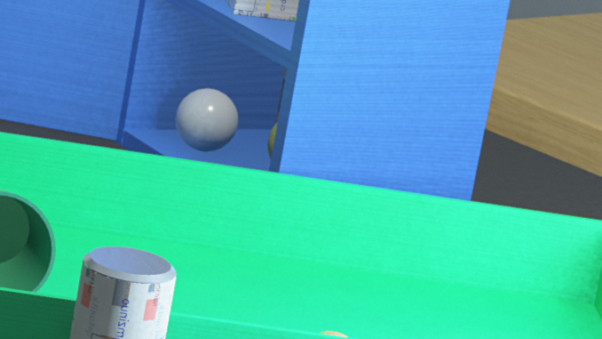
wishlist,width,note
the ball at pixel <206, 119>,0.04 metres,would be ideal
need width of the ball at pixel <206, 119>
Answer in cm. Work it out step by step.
Depth ≈ 297.2 cm
Opposite edges: (176, 120), (237, 120)
Apparent size = 237 - 176 = 61 px
Focal length ≈ 3300 px
Physical size = depth · apparent size / focal length = 297.2 · 61 / 3300 = 5.5 cm
